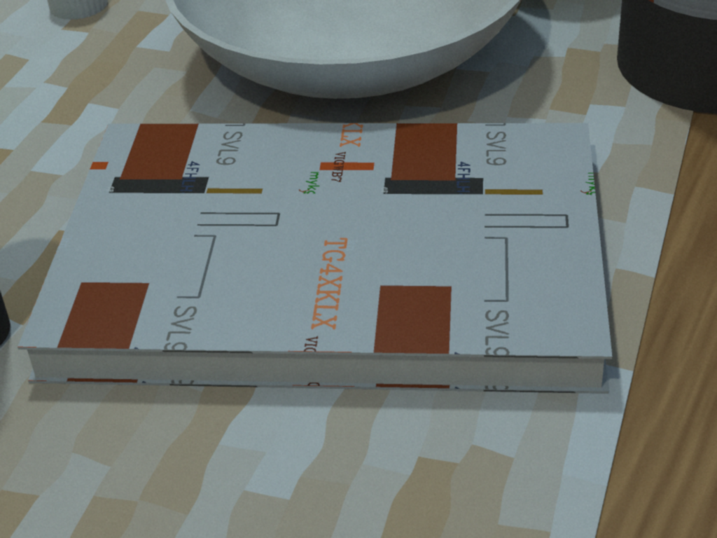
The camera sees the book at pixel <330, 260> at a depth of 40.9 cm.
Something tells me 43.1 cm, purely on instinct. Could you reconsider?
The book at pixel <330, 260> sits 40.9 cm from the camera.
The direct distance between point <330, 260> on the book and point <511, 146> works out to 8.6 cm.
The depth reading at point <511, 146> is 45.2 cm.
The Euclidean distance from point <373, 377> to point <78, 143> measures 17.8 cm.
